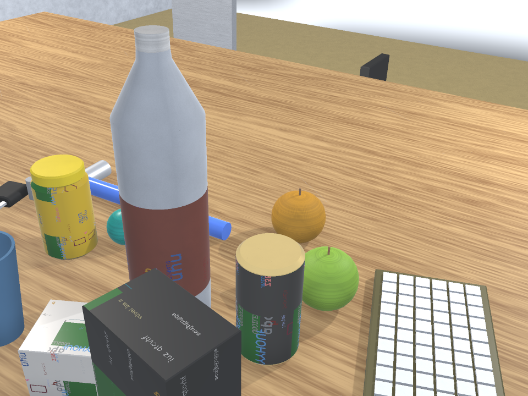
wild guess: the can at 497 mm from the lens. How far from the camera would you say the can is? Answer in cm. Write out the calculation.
Physical size ~ 13.2 cm
Edge pixels: (270, 233), (270, 364)
Apparent size = 364 - 233 = 131 px
Focal length ~ 570 px
Depth = focal length * physical size / apparent size = 570 * 13.2 / 131 = 57.4 cm
